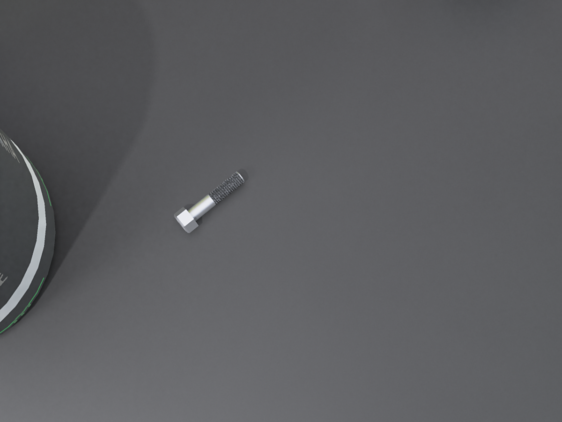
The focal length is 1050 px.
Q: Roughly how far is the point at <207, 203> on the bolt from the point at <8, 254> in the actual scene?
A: 8.2cm.
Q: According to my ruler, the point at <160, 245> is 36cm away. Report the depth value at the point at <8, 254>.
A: 30.4cm.
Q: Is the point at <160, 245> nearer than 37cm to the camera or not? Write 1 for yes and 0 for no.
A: 1
